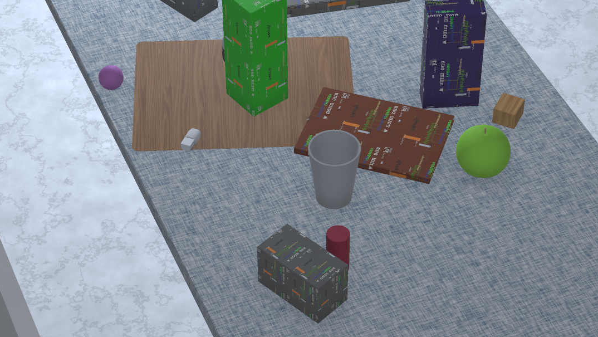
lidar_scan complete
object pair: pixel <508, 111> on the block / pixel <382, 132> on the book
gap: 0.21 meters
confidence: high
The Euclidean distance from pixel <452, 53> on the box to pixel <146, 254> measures 1 meter.
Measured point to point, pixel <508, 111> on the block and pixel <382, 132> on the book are 0.21 meters apart.
